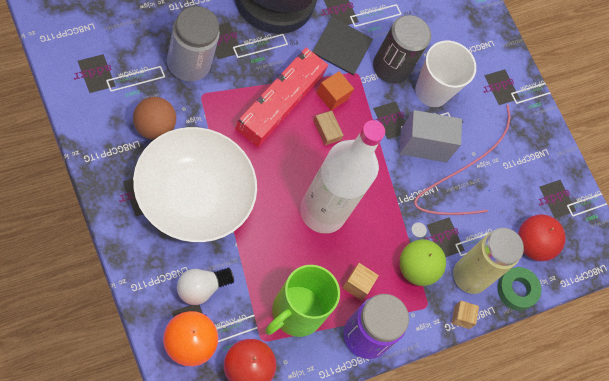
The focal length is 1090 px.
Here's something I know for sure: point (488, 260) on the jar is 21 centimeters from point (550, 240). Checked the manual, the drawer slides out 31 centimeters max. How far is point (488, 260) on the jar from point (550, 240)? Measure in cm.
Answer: 21 centimeters
